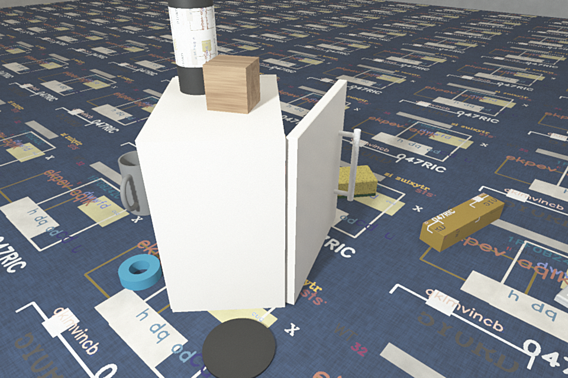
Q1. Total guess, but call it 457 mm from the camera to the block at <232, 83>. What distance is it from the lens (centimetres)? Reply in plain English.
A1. Relative to the camera, the block at <232, 83> sits at a depth of 50.2cm.

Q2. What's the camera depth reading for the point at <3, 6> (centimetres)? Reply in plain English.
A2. The range from the camera to the point at <3, 6> is 312.9cm.

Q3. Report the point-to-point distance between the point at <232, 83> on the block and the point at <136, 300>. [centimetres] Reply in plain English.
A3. Measured in 3D, the distance from the point at <232, 83> on the block to the point at <136, 300> is 35.7cm.

